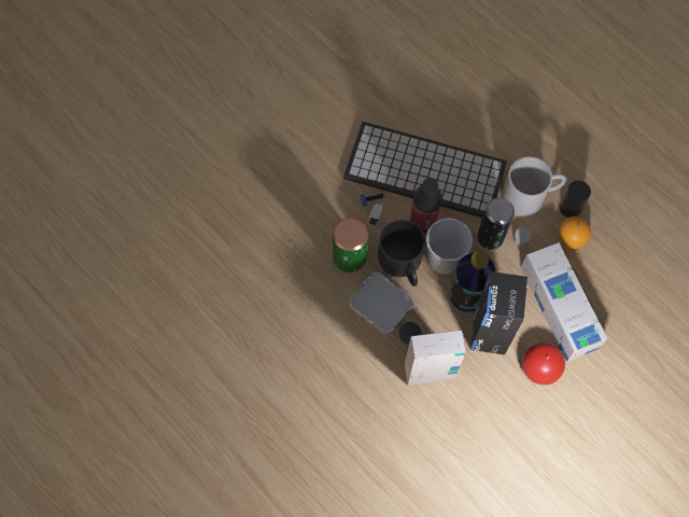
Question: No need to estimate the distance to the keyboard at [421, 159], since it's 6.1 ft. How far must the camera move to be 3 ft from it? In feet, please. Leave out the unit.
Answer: 3.1

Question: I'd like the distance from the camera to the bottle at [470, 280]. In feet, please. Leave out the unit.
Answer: 5.4

